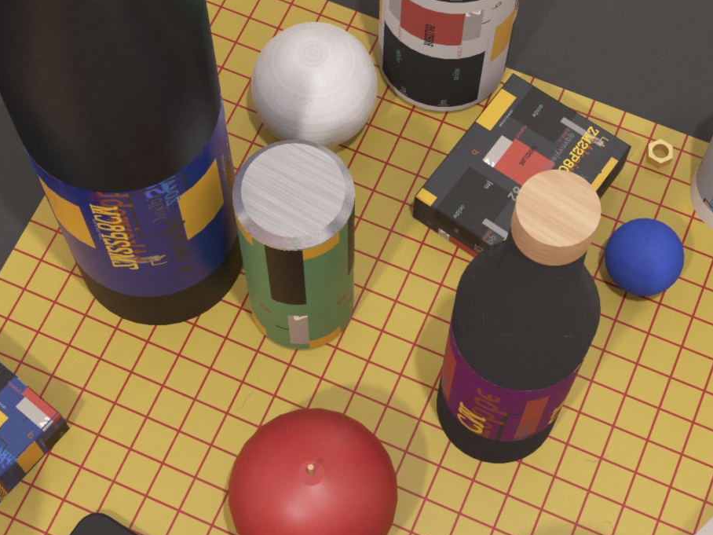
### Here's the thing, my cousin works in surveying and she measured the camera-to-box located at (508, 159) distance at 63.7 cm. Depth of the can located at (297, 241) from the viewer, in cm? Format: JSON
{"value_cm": 52.1}

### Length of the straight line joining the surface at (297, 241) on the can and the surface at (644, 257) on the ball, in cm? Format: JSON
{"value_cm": 17}

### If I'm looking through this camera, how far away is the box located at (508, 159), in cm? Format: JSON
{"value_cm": 63.7}

